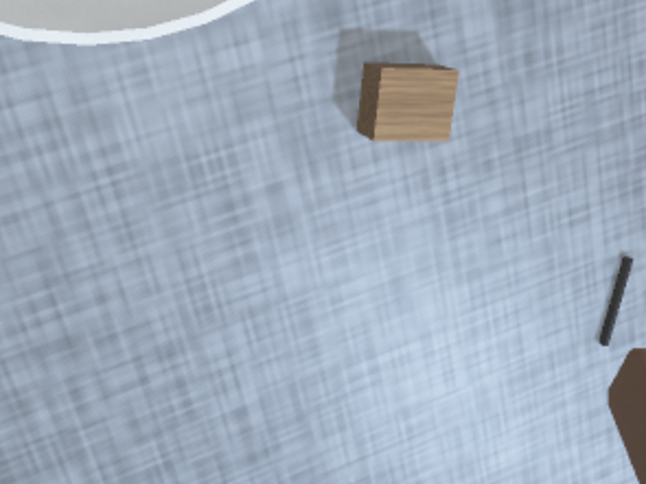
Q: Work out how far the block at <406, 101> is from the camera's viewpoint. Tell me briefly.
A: Close to 23.8 cm.
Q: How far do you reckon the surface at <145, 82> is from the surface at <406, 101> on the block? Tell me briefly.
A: About 9 cm, straight-line.
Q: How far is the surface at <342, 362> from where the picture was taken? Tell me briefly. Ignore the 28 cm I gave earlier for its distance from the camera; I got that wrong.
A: 28.9 cm, roughly.
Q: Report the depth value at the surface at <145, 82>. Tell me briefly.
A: The camera is 21.6 cm from the surface at <145, 82>.
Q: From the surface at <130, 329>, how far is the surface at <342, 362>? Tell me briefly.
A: Roughly 8.8 cm.
